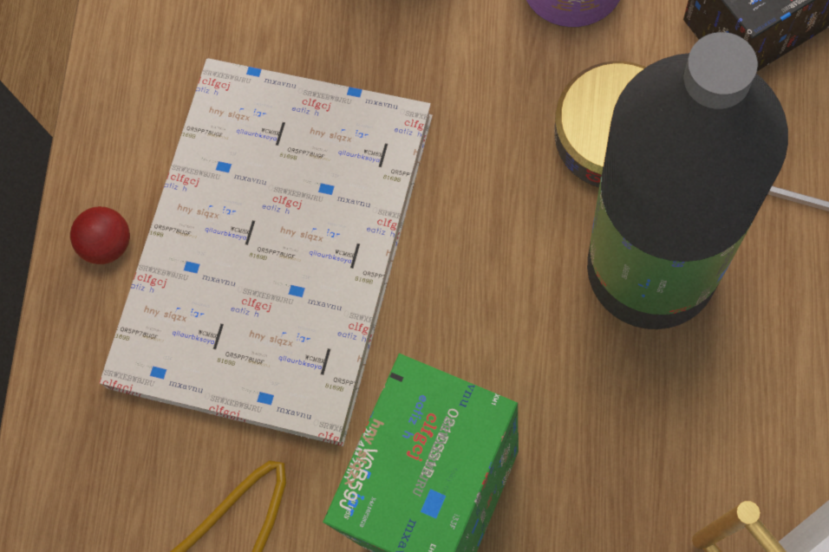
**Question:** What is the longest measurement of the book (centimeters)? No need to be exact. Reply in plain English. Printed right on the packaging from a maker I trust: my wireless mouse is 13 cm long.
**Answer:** Along its longest axis, the book measures 24 cm.

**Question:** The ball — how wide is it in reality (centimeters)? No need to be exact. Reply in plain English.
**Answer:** In reality, the ball is 4 cm wide.

